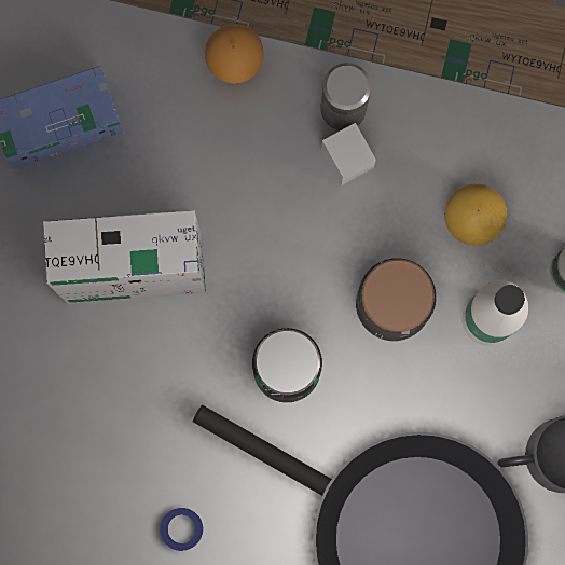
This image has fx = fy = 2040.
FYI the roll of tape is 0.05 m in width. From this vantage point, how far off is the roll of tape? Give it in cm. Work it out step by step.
Physical size = 5.0 cm, as given
Opposite edges: (160, 529), (202, 529)
Apparent size = 202 - 160 = 42 px
Depth = focal length * physical size / apparent size = 2040 * 5.0 / 42 = 242.9 cm
